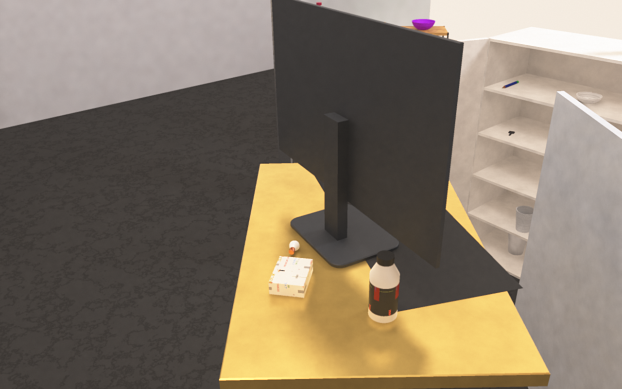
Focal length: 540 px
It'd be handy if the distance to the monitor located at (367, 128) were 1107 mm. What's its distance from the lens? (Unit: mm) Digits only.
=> 1008
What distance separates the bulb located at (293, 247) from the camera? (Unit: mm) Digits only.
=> 1141
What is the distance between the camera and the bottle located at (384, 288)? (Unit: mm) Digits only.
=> 915
